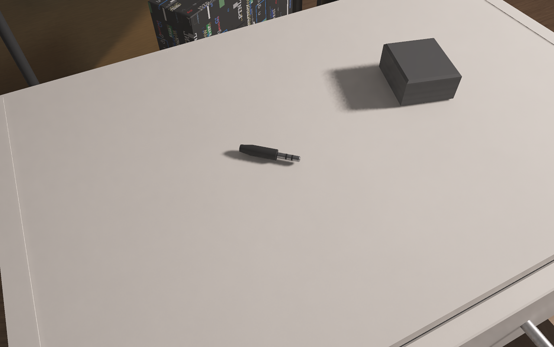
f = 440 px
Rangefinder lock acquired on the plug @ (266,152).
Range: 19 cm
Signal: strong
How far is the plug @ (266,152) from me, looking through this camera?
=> 19 cm
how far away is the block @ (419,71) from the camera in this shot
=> 20.7 cm
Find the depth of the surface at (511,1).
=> 193.6 cm
